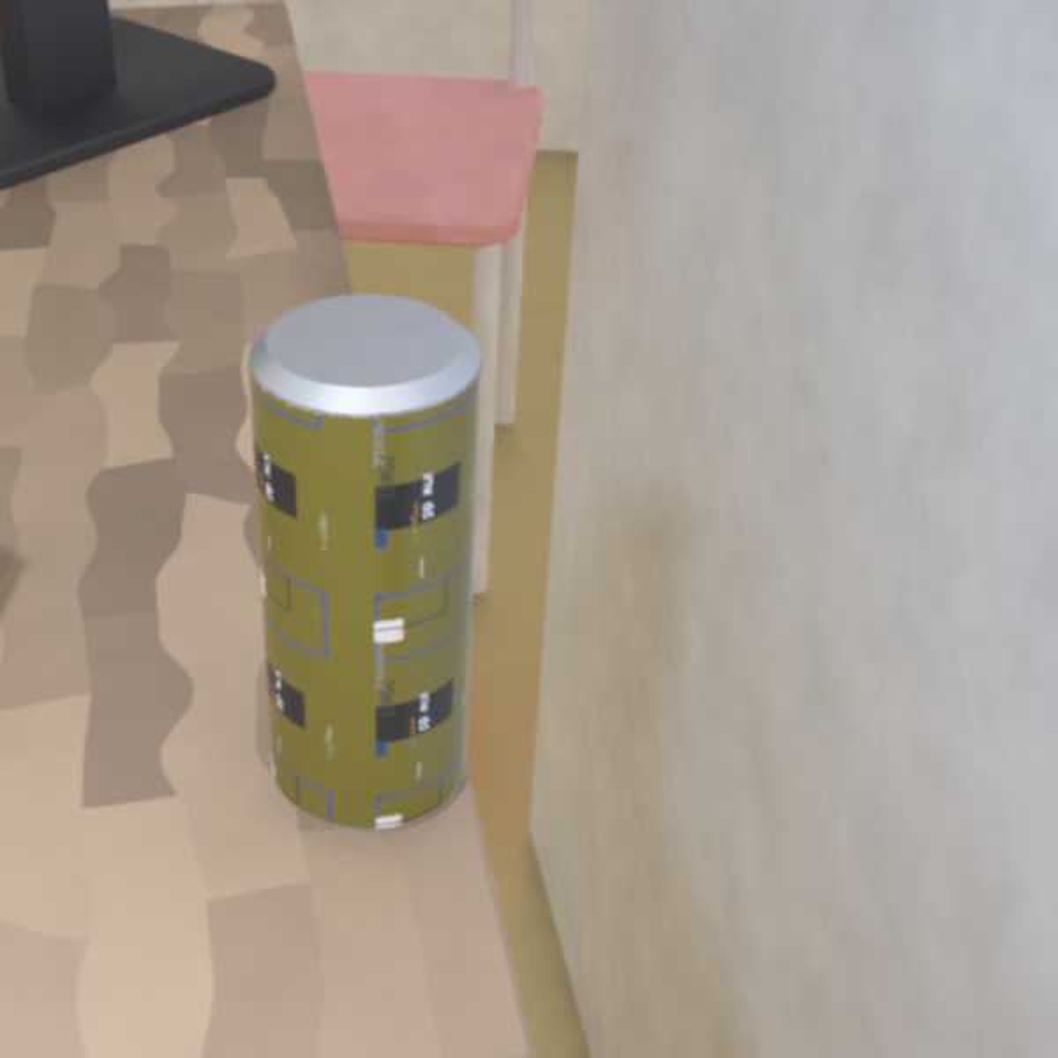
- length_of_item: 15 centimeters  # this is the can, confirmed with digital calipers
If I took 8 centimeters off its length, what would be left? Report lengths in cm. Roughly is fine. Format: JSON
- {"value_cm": 7}
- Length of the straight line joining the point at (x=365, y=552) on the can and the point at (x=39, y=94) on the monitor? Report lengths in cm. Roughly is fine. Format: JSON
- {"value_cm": 60}
